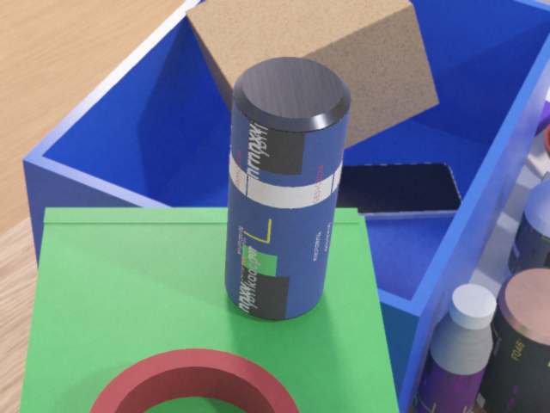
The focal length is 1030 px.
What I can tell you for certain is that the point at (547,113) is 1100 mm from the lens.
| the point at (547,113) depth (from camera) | 1100 mm |
